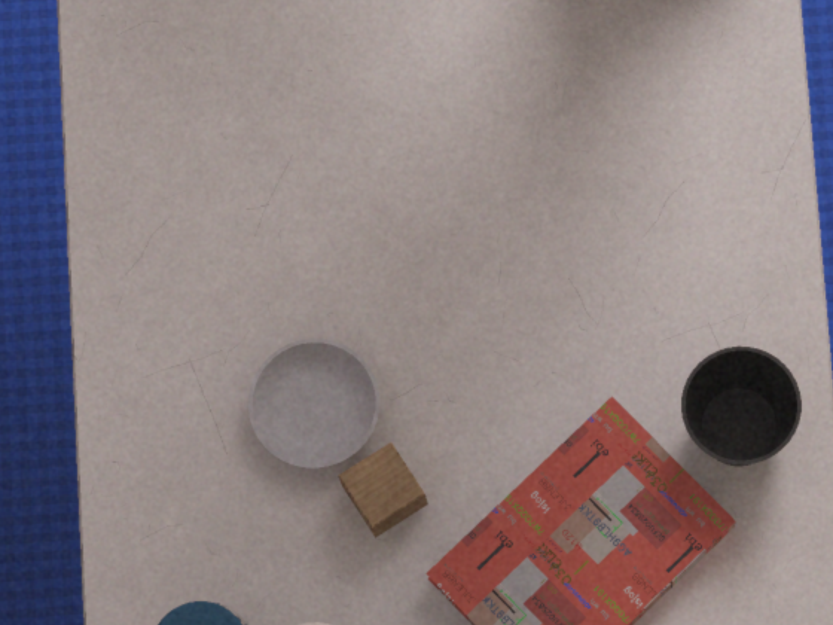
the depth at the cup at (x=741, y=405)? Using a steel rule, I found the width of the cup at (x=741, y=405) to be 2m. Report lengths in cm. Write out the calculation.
2m can't be right, so I'll go by the picture.
True span ≈ 8.3 cm
Edge pixels: (682, 406), (801, 406)
Apparent span = 801 − 682 = 119 px
Focal length ≈ 4180 px
Depth = focal length × true span / apparent span = 4180 × 8.3 / 119 = 291.5 cm
